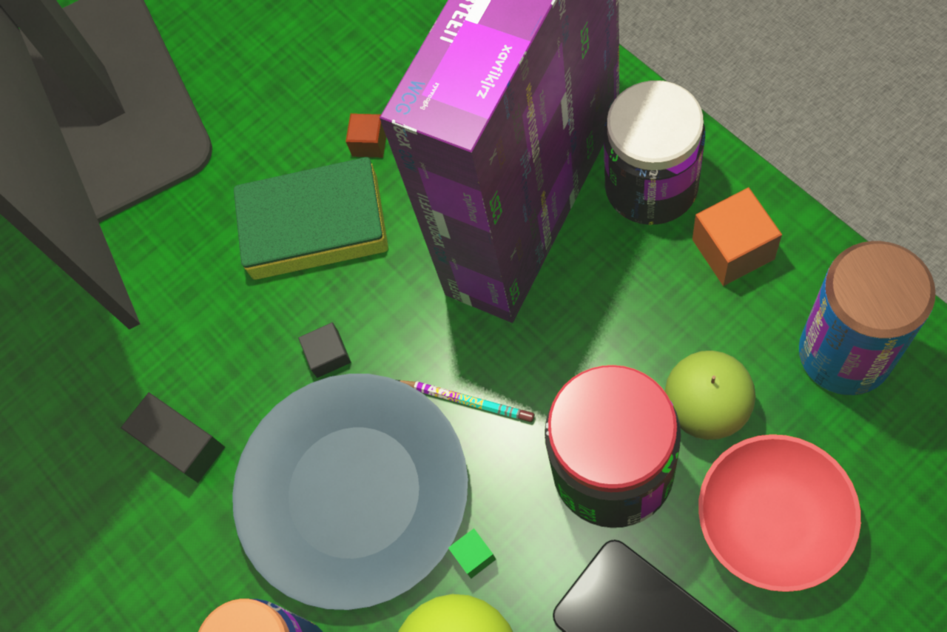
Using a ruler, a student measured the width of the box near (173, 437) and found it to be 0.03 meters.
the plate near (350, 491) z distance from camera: 0.75 meters.
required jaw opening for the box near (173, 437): 0.03 meters.
